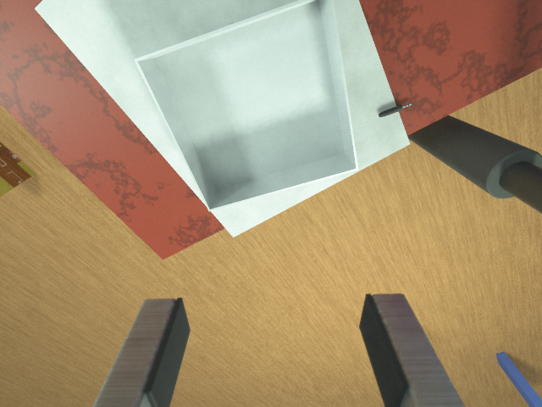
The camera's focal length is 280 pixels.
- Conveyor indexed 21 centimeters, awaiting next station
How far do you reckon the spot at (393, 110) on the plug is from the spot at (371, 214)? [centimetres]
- It comes to 133 centimeters.
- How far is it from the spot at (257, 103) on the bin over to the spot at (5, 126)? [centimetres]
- Roughly 157 centimeters.
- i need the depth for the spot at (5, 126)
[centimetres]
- About 133 centimeters.
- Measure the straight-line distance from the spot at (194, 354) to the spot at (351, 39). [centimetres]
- Around 257 centimeters.
